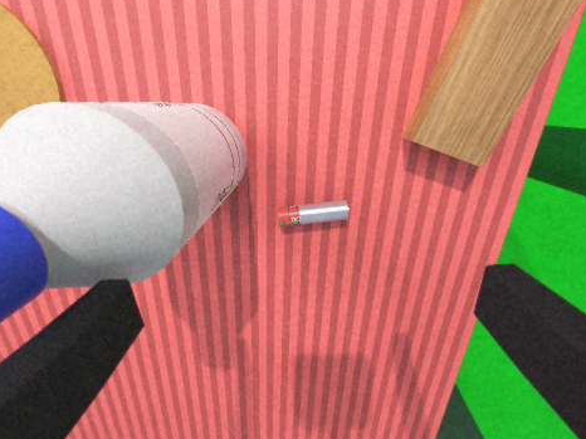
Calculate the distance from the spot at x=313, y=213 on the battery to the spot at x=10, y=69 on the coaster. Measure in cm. 21.3 centimetres
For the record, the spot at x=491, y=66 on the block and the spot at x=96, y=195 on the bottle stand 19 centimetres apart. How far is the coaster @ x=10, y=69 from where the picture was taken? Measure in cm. 18.6 centimetres
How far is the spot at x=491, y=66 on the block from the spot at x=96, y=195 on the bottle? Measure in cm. 19 centimetres
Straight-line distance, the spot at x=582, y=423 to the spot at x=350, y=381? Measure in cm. 24.7 centimetres
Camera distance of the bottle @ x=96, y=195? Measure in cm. 8 centimetres
